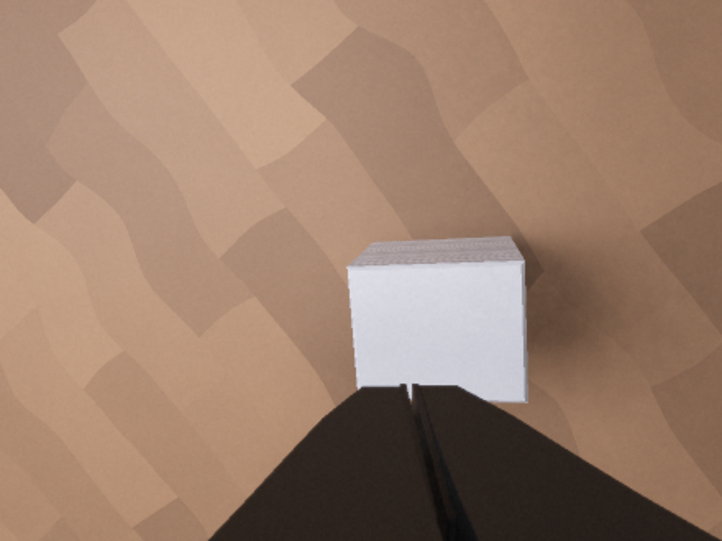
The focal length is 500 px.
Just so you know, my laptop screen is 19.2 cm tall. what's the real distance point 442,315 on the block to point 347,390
~8.6 cm
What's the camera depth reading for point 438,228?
The camera is 20.3 cm from point 438,228.
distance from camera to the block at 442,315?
Close to 15.9 cm.
